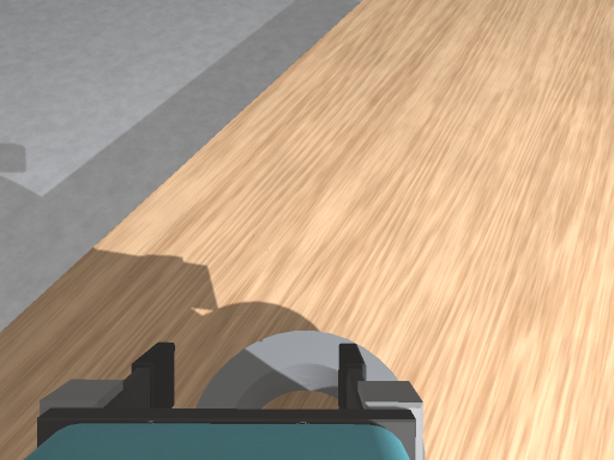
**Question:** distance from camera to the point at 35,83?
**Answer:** 204.6 centimeters

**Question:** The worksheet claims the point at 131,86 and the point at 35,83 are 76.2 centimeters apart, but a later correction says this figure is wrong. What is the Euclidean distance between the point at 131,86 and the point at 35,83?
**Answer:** 47.4 centimeters

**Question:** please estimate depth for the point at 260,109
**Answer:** 42.4 centimeters

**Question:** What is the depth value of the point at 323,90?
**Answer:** 44.3 centimeters

